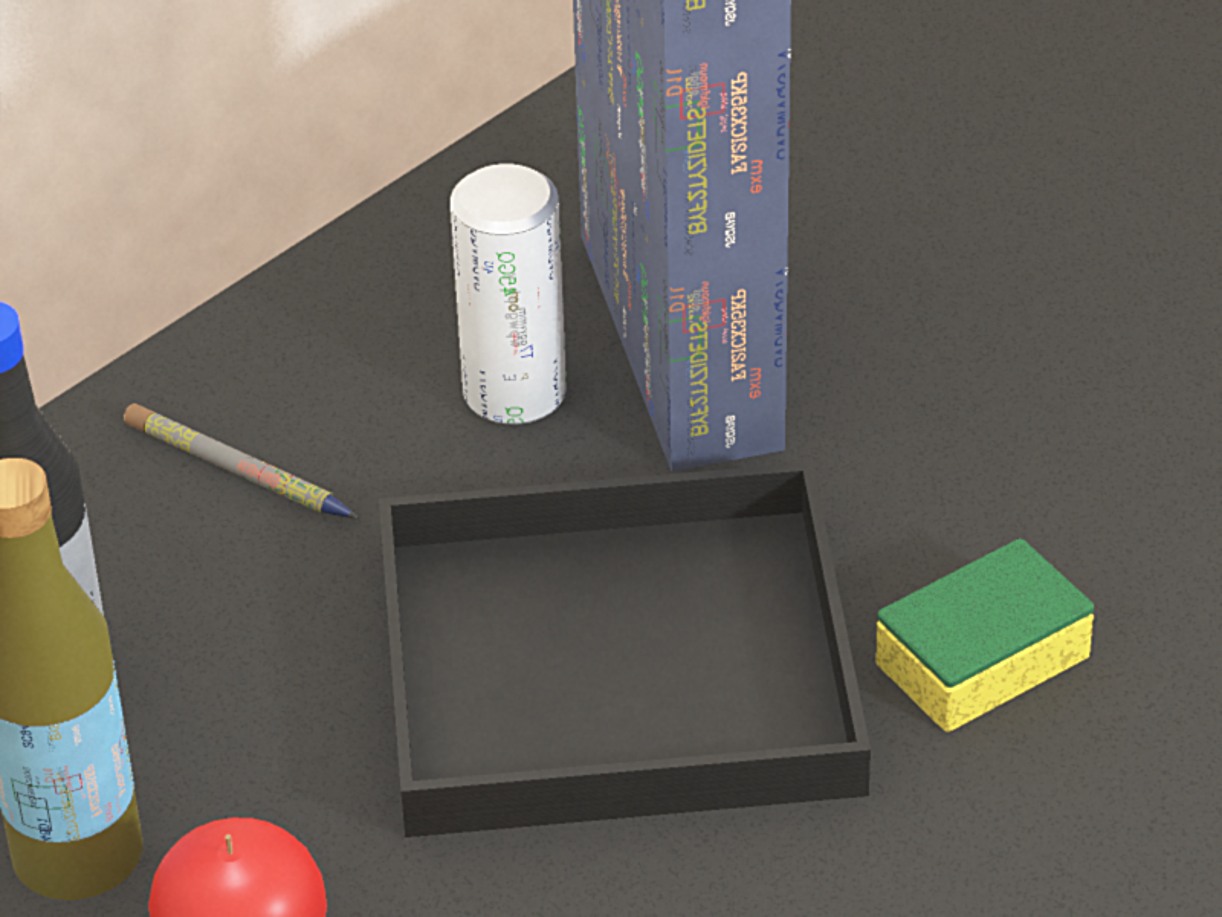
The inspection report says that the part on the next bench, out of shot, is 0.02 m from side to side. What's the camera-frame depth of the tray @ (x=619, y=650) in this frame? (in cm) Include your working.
Actual size ~ 21.3 cm
Opposite edges: (391, 668), (845, 628)
Size in pixels = sqrt((845 - 391)**2 + (668 - 628)**2) = 456 px
Focal length ~ 3700 px
Distance = focal length * actual size / size in pixels = 3700 * 21.3 / 456 = 172.8 cm
